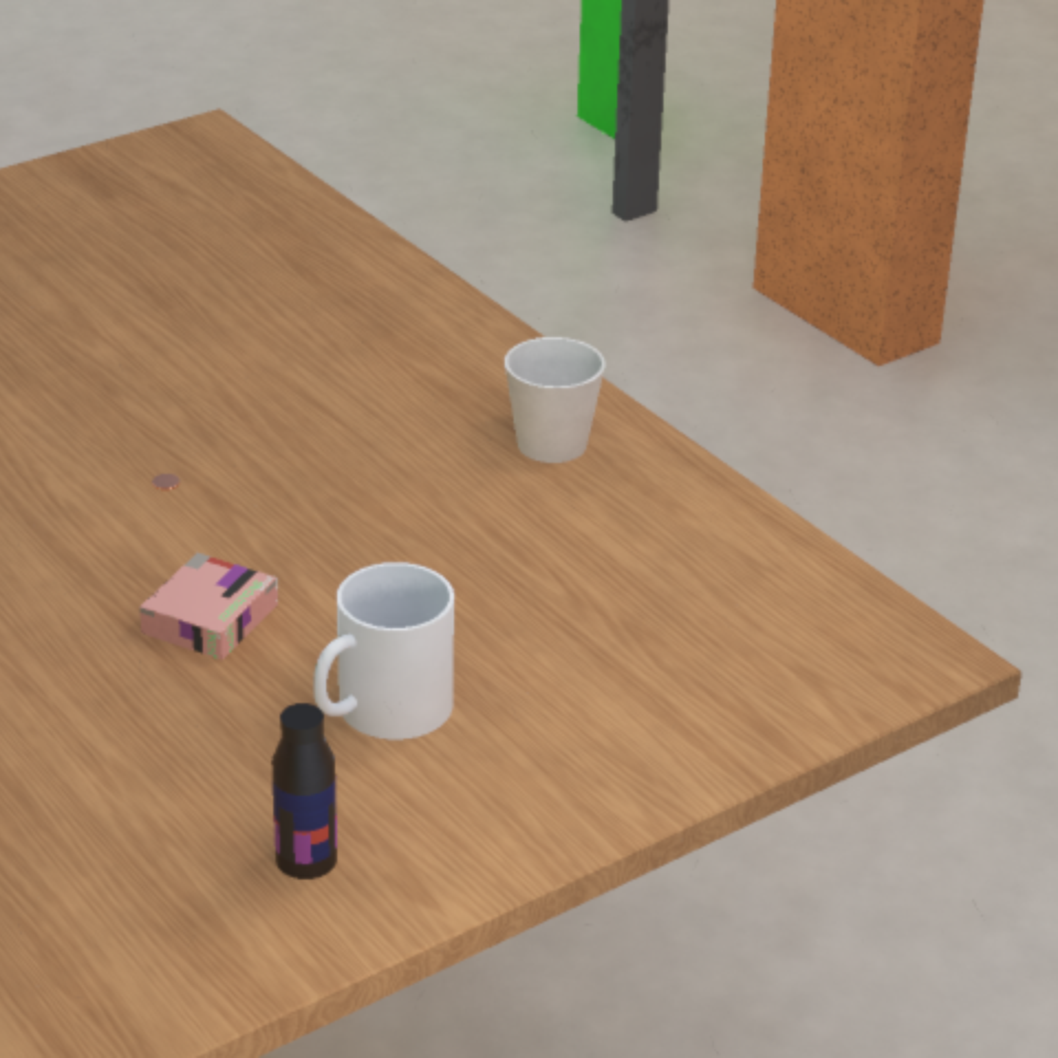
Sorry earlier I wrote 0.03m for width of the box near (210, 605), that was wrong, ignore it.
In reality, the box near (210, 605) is 0.08m wide.
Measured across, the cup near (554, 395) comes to 0.07m.
